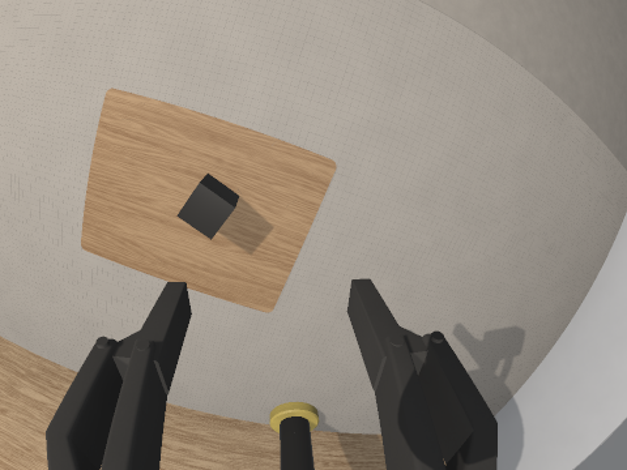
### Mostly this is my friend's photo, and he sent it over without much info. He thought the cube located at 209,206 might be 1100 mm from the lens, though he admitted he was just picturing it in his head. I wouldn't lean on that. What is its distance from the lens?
That's 310 mm.

